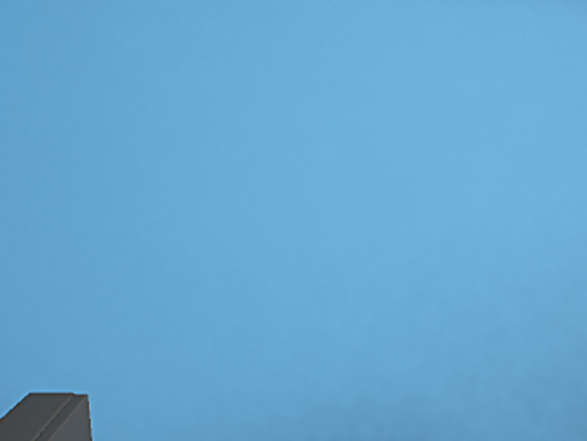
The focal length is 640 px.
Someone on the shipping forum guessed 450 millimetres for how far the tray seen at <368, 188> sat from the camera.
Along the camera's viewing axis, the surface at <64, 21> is 163 millimetres out.
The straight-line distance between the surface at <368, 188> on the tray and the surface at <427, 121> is 22 millimetres.
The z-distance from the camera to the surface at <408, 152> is 147 millimetres.
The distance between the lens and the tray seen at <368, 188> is 146 millimetres.
